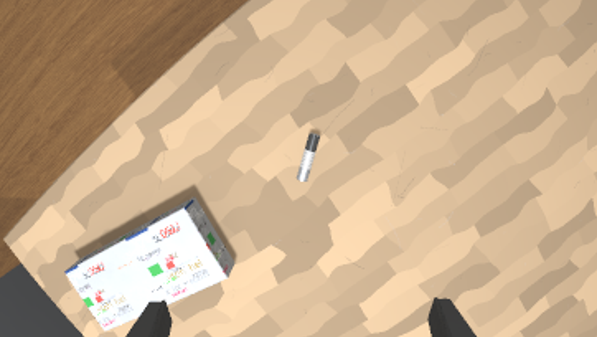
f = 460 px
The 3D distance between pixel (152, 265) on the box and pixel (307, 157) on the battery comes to 7in.
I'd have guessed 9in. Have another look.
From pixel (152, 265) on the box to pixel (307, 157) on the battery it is 7in.
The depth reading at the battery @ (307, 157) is 16in.
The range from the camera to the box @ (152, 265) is 16in.
